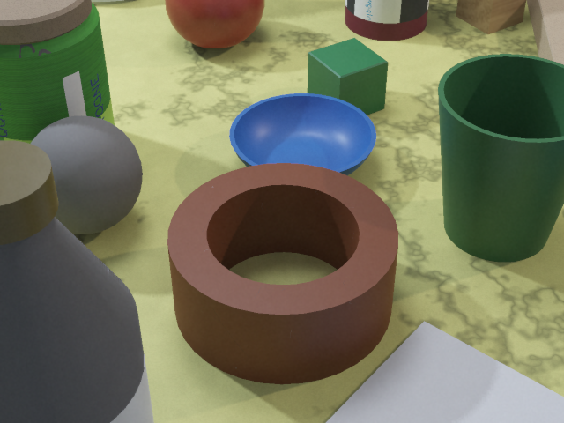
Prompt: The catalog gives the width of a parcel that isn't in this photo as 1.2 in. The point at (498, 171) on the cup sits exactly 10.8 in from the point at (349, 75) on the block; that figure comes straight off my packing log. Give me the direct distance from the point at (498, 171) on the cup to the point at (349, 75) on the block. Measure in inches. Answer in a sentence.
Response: As the crow flies, the point at (498, 171) on the cup to the point at (349, 75) on the block is 10.8 in.

